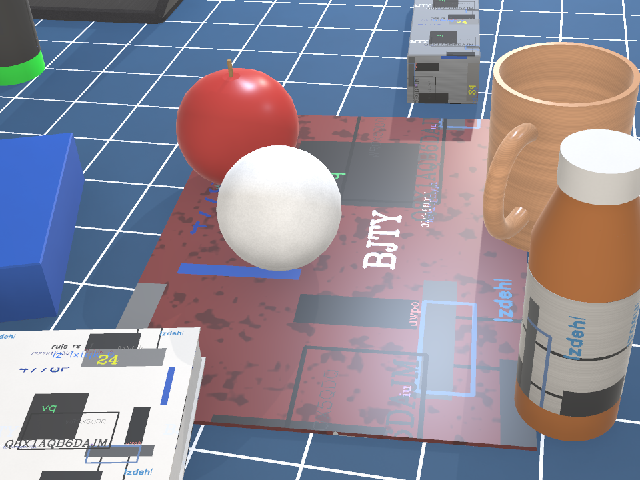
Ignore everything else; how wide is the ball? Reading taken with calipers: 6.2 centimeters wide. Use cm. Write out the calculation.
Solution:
Real size = 6.2 cm (given)
So the width is 6.2 cm.
